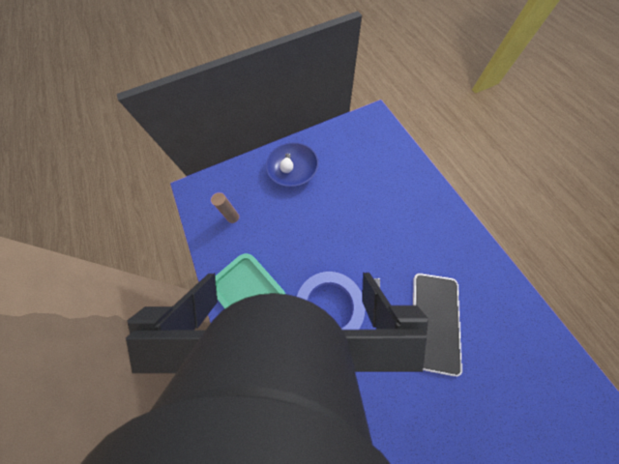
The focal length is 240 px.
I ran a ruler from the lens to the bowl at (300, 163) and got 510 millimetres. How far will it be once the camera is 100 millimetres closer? That would be 410 millimetres.
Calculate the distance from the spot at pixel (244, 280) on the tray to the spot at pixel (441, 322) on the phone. It comes to 331 millimetres.
